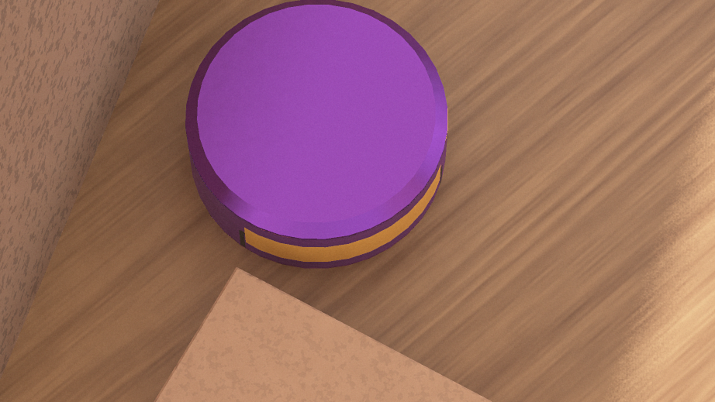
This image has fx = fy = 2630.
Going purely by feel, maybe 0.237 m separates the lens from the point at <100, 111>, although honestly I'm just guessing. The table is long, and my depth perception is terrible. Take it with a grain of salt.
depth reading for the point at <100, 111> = 0.867 m
